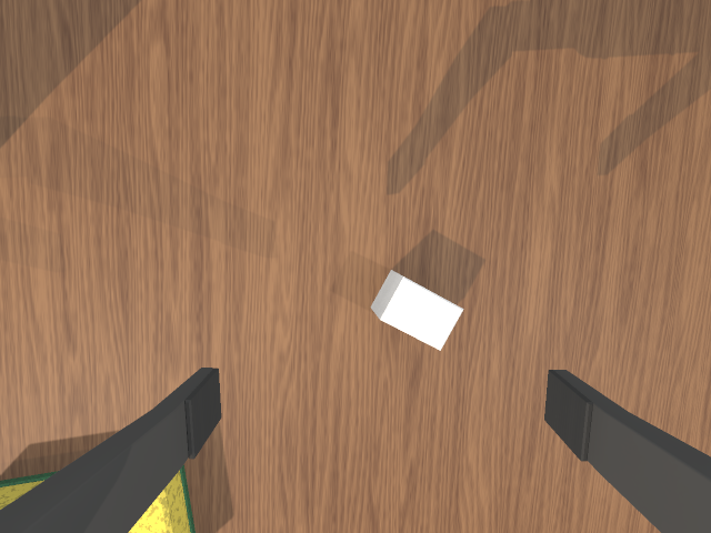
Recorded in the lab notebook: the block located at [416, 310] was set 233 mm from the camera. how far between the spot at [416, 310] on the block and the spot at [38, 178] I get 248 mm.
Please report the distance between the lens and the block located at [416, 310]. It's 233 mm away.
